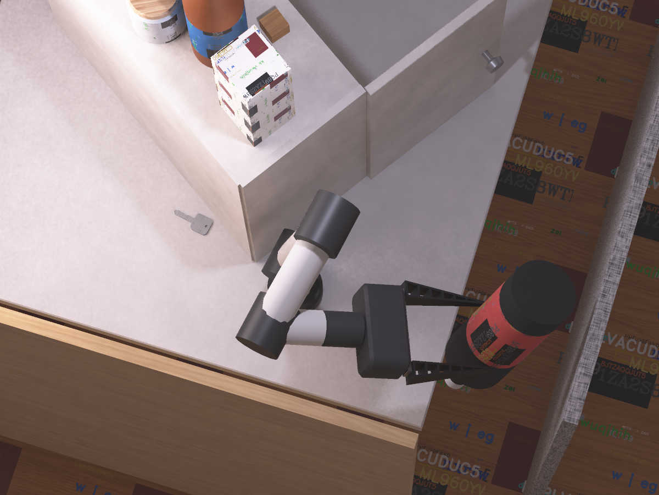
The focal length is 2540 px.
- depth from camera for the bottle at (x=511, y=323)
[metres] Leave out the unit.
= 3.2
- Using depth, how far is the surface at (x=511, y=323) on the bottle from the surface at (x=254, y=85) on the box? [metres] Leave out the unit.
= 0.45
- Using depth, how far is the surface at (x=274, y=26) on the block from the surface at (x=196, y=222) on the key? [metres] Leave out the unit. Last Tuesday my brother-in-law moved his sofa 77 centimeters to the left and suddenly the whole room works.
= 0.49
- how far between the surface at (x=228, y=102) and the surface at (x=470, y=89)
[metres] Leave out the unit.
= 0.56
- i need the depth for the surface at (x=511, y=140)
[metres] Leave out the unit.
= 4.55
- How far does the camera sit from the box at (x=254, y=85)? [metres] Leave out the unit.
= 3.09
